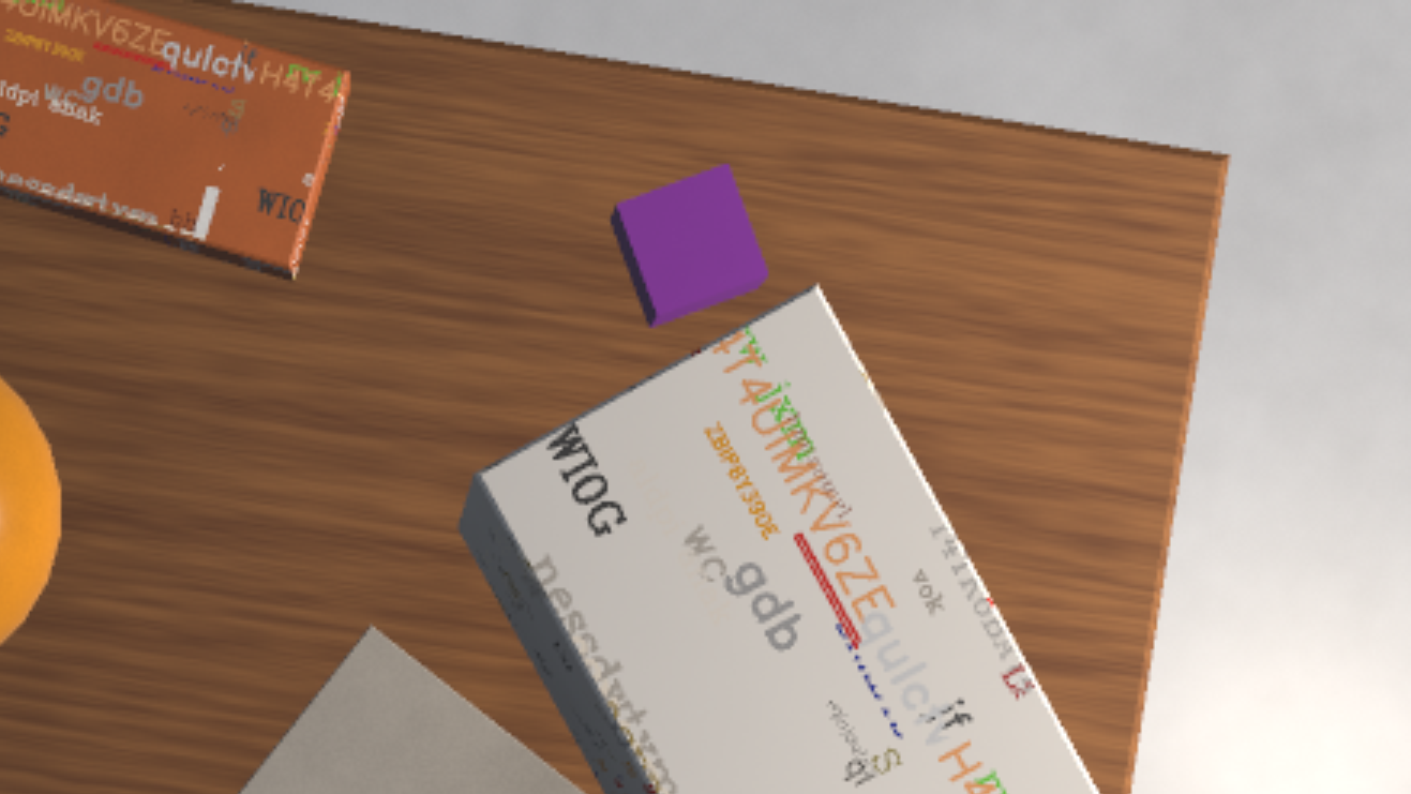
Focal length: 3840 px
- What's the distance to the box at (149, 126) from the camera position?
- 79 cm
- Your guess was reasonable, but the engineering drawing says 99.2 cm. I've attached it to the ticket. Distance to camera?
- 99.2 cm
